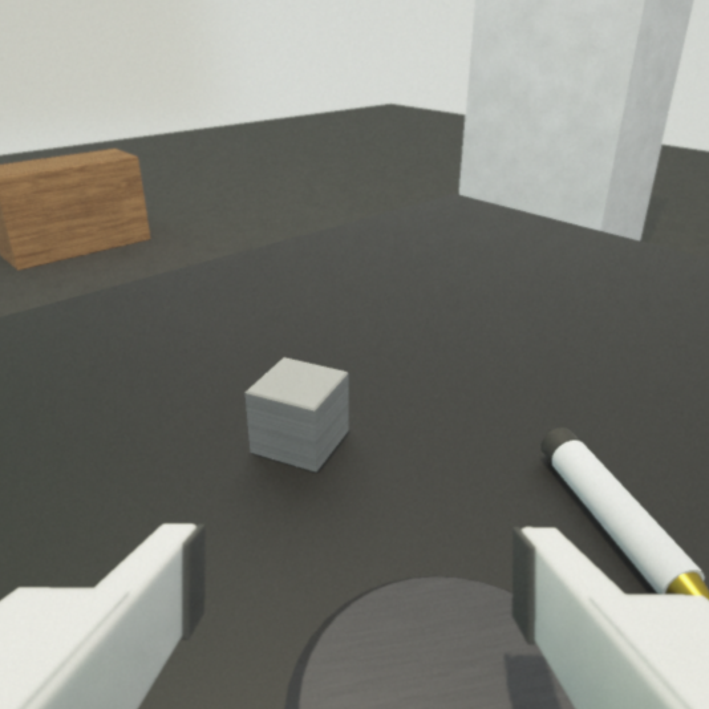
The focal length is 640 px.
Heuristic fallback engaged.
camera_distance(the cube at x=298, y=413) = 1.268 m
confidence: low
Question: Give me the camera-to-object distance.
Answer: 0.275 m

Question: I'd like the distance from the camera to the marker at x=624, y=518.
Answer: 0.243 m

